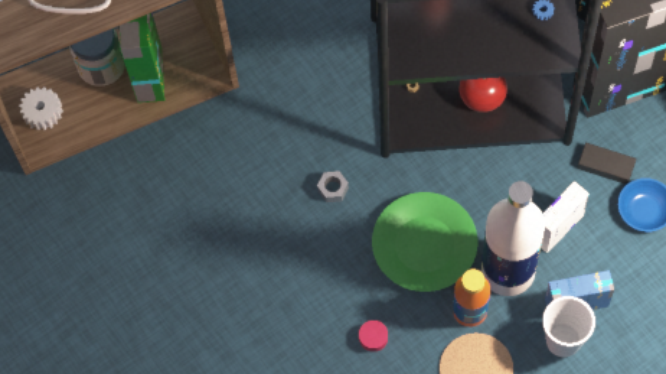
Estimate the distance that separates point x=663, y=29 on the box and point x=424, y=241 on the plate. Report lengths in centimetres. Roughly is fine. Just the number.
45
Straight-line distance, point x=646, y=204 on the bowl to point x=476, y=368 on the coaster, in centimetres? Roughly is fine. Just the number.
34
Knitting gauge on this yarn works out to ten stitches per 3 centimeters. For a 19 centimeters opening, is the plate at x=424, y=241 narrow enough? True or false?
true
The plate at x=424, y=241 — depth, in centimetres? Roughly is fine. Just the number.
262
